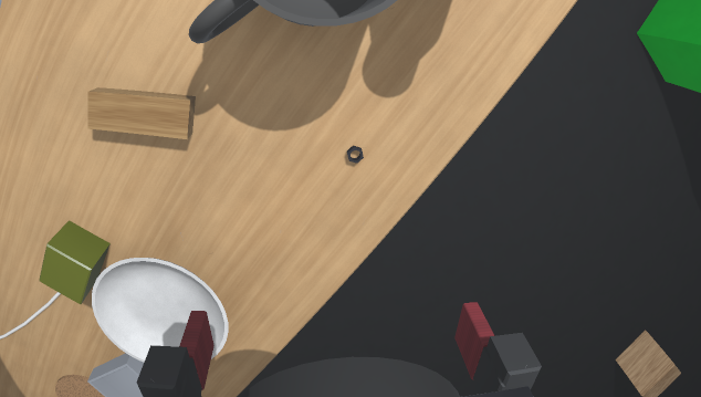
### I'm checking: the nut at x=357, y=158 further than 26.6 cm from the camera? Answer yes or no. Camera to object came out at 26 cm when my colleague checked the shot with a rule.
no

